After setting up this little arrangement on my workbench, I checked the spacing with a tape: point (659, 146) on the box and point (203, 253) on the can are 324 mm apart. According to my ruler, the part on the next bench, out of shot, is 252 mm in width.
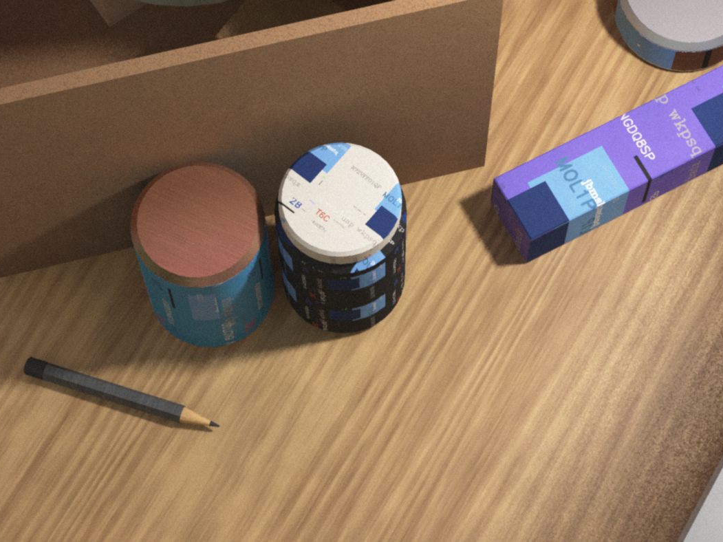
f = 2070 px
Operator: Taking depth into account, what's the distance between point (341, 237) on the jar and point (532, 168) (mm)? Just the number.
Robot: 181
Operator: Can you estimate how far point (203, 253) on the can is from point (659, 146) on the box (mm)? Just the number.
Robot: 324
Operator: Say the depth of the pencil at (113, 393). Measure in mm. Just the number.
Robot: 1357
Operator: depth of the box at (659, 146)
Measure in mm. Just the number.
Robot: 1382
